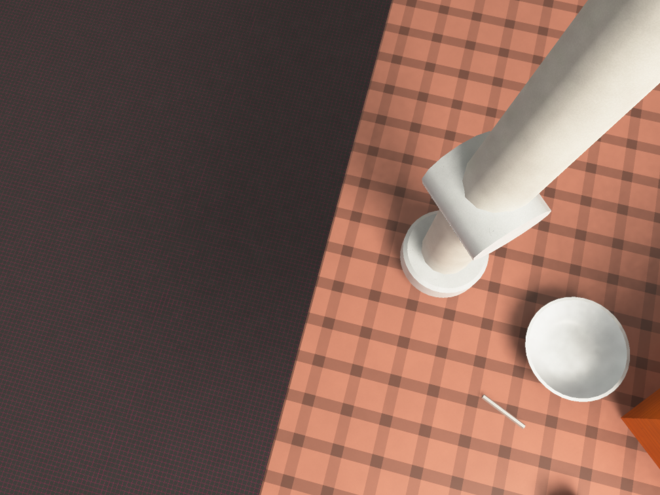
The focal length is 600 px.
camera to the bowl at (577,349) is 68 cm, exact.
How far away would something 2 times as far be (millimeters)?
That comes to 1360 mm.
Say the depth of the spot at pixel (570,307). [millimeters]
That's 678 mm.
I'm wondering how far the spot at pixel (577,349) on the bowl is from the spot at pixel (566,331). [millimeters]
Straight line: 23 mm.
